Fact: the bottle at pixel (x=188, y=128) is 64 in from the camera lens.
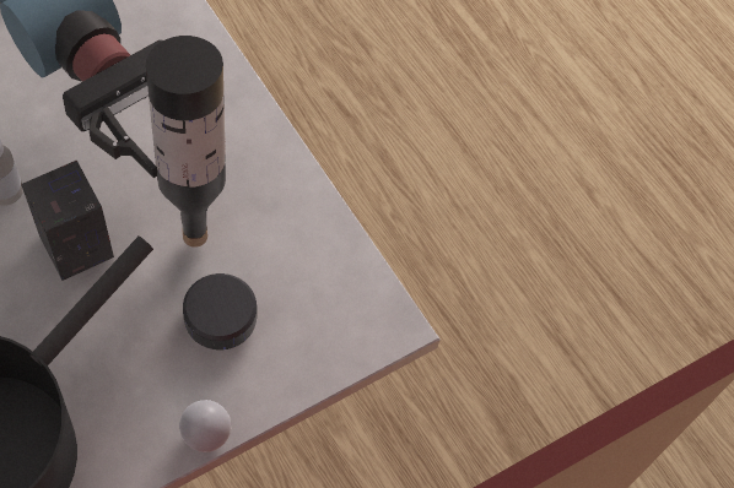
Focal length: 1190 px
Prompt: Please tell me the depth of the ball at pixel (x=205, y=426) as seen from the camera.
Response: 68.6 in.

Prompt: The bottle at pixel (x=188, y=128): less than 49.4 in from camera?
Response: Nope.

